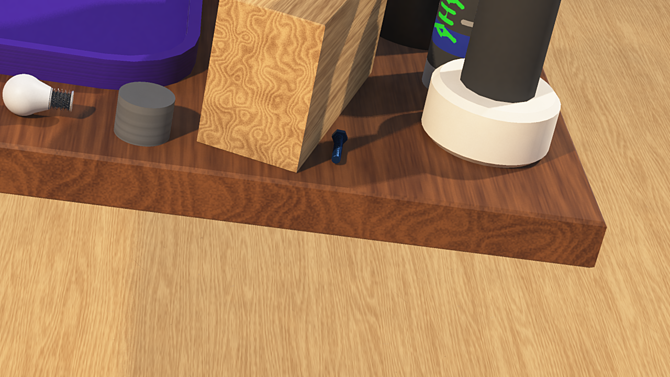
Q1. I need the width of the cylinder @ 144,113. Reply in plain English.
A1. For the cylinder @ 144,113, the width is 2.9 cm.

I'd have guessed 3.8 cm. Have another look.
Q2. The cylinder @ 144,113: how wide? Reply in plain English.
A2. The span of the cylinder @ 144,113 from edge to edge is 2.9 cm.

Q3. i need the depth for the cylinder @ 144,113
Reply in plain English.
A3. The distance between the lens and the cylinder @ 144,113 is 82.5 cm.

